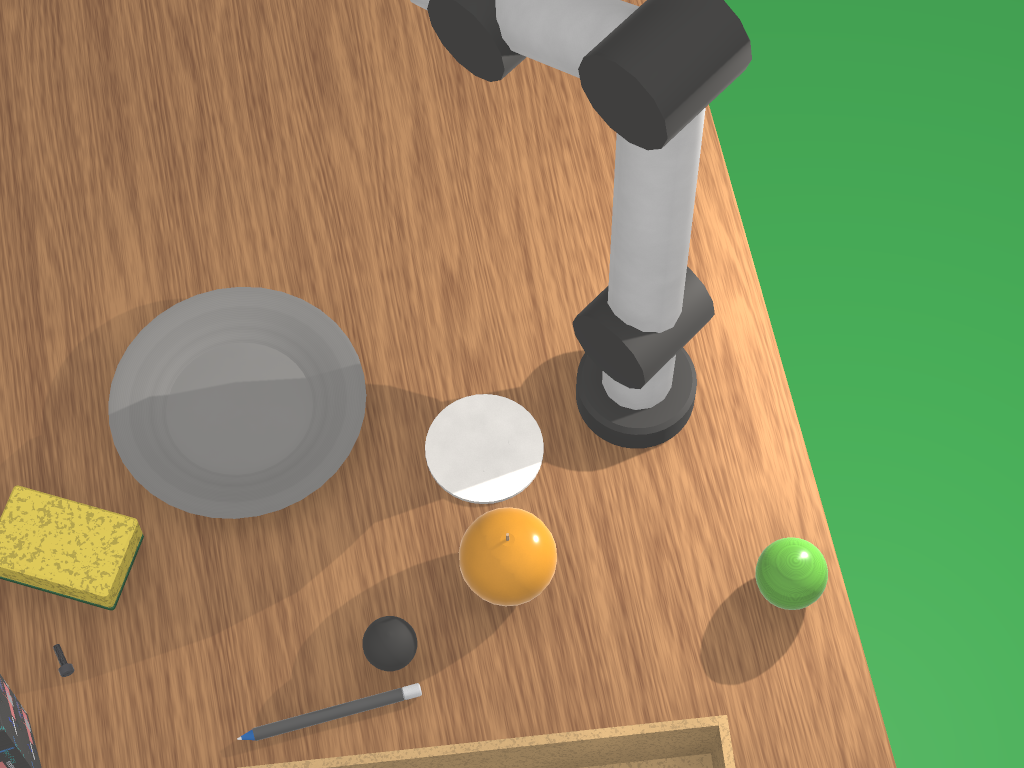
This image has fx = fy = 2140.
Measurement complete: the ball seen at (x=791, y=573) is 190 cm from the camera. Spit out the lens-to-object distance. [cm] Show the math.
Distance = 190.0 cm, as given
No estimate is needed, so the answer is 190.0 cm.
